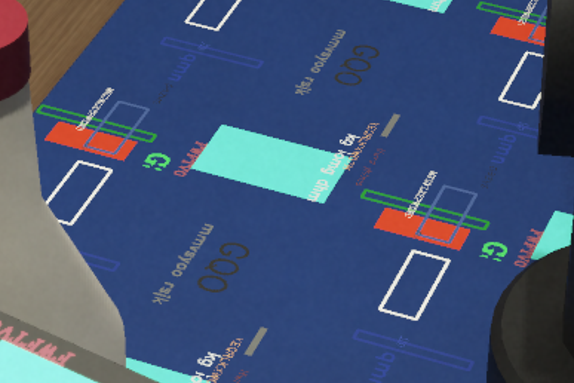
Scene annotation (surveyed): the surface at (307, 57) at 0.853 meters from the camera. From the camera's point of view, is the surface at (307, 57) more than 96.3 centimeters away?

No.

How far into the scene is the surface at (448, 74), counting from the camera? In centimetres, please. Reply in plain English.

84.6 centimeters from the camera.

